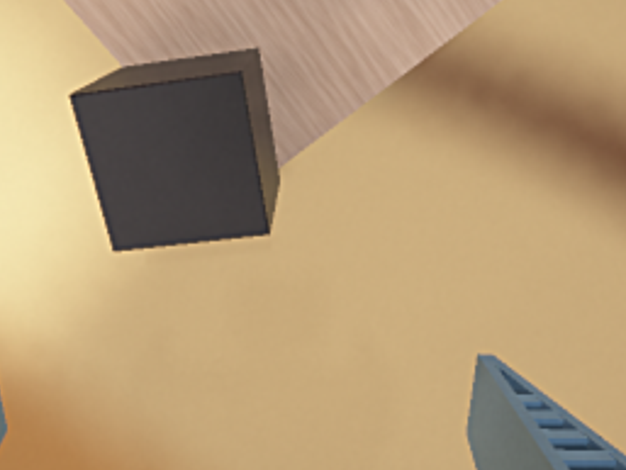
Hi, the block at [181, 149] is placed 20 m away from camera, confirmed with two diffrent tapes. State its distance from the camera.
That 20 m doesn't fit this picture. I'd estimate 20cm.
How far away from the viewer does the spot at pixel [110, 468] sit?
33cm
